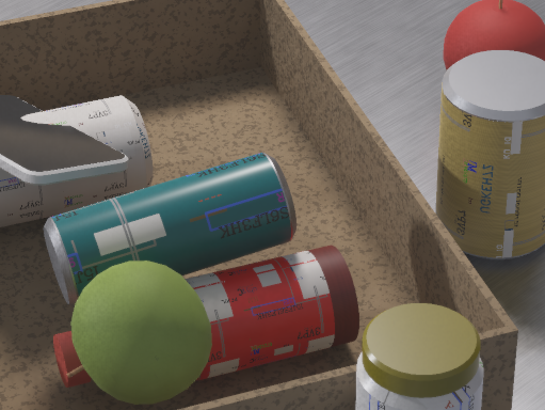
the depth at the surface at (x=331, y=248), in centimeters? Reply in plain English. Roughly 111.6 centimeters.
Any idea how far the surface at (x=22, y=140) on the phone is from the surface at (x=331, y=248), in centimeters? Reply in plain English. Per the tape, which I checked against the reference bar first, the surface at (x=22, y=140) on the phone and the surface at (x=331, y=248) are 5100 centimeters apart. It looks closer to 19.9 centimeters, so I'd double-check that 5100 centimeters.
